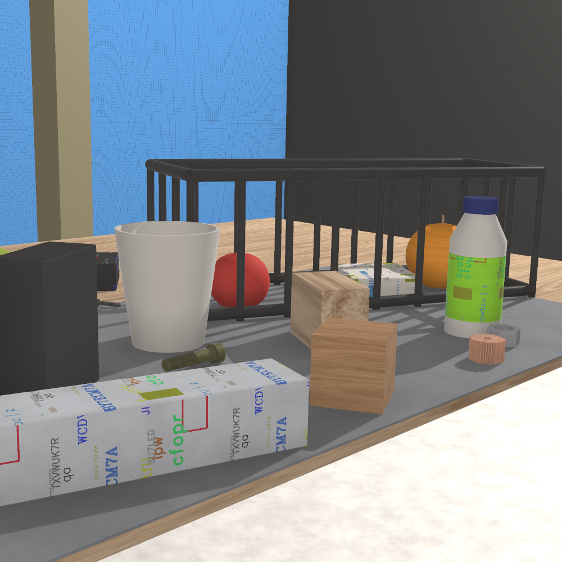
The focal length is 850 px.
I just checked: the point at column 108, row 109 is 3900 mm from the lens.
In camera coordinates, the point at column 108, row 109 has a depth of 3900 mm.
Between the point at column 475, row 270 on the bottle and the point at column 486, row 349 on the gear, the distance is 104 mm.
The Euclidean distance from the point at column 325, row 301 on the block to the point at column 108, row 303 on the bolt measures 293 mm.
